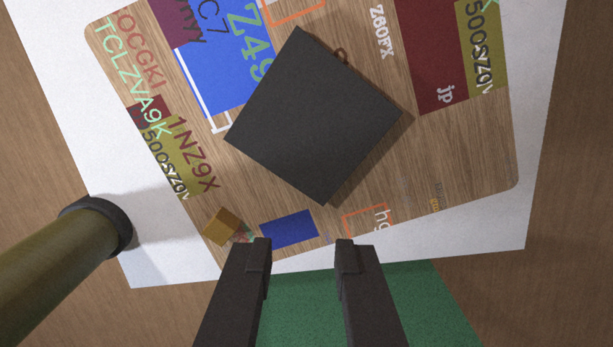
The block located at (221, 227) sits 14 inches from the camera.
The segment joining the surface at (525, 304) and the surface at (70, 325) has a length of 81.4 inches.
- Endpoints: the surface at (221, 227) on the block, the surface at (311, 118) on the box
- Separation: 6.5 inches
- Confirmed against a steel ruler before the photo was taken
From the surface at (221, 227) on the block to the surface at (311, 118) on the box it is 6.5 inches.
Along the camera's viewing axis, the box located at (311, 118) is 11.5 inches out.
